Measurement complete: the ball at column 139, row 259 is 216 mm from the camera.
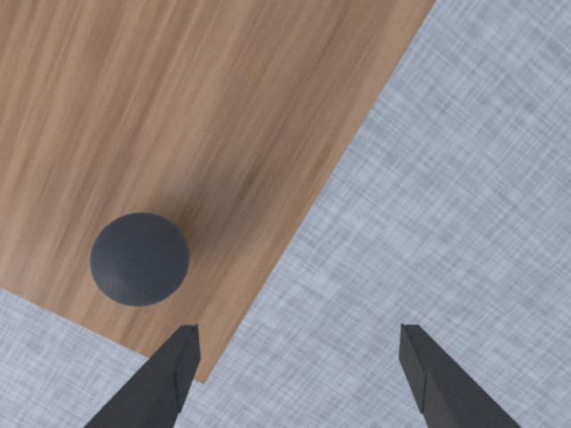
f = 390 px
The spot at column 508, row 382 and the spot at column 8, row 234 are 381 mm apart.
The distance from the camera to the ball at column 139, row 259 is 216 mm.
